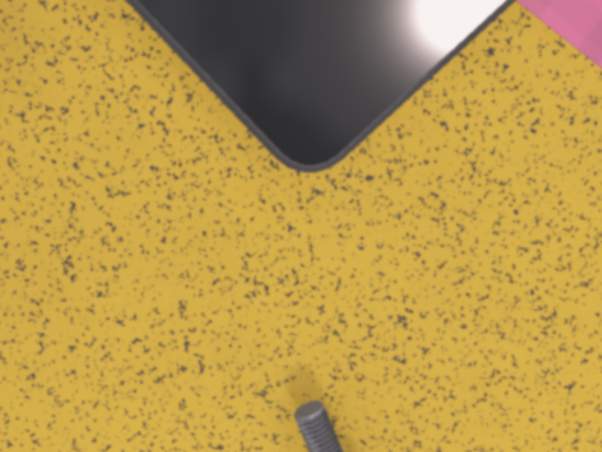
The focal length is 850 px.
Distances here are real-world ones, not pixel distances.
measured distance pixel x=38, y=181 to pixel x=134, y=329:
1.7 inches
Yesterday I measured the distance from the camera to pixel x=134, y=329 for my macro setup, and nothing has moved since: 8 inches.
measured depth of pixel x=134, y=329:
8 inches
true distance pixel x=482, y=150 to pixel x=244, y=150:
2.2 inches
